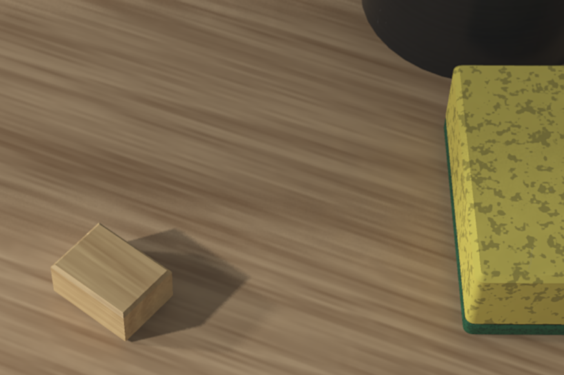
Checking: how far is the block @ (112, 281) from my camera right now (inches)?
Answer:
22.6 in.
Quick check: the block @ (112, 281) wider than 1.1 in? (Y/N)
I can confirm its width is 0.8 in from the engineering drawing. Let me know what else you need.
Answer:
N.
